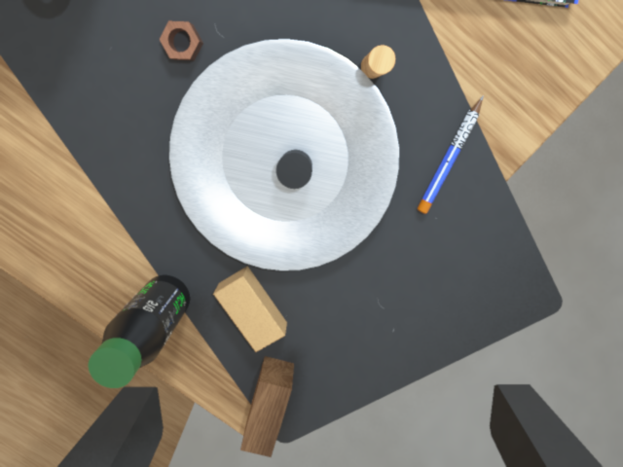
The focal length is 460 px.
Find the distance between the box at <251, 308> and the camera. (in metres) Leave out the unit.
0.387

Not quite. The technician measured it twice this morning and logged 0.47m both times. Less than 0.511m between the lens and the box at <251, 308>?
Yep.

